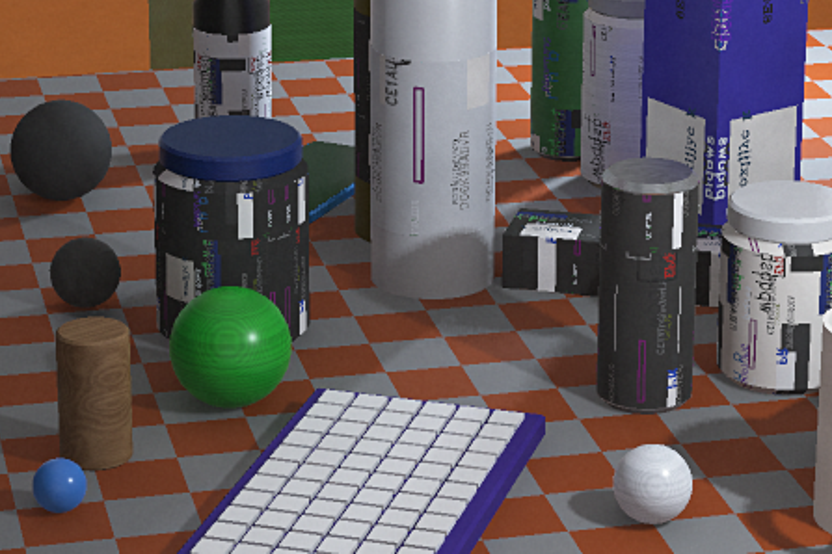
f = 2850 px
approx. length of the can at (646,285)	0.14 metres
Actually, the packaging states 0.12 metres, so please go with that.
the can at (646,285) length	0.12 metres
